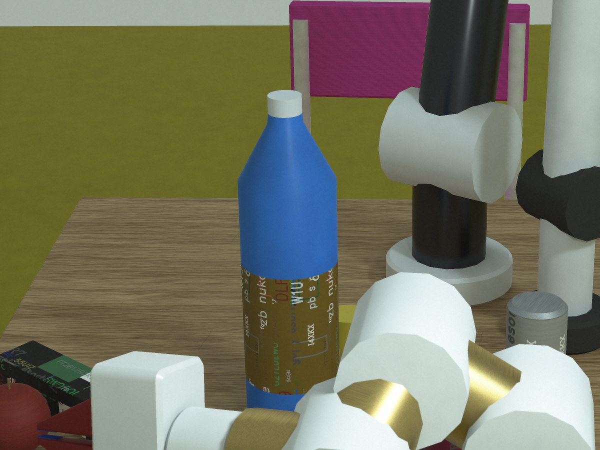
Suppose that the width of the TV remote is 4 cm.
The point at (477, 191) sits 157.6 cm from the camera.
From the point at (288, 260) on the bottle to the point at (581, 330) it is 35.1 cm.
